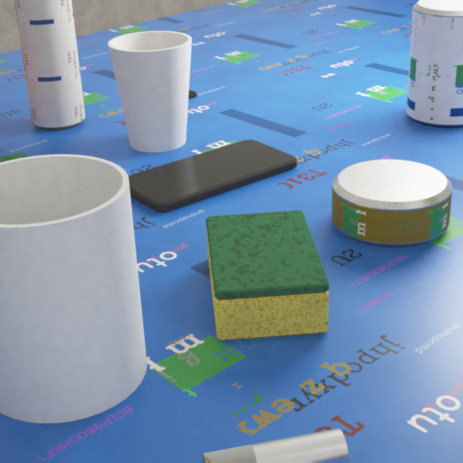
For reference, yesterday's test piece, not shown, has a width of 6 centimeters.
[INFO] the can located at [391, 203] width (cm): 8.2
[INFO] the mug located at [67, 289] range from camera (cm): 39.7
